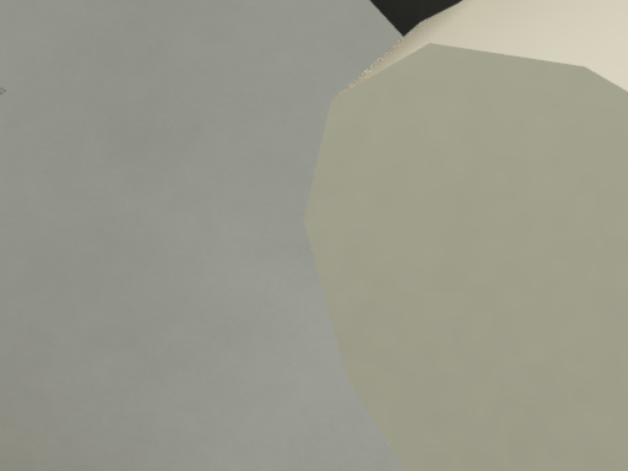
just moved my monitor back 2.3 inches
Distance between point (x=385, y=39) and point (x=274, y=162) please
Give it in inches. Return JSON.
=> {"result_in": 1.4}
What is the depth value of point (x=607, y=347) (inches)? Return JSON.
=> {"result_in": 24.3}
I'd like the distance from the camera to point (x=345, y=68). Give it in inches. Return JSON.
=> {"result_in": 43.3}
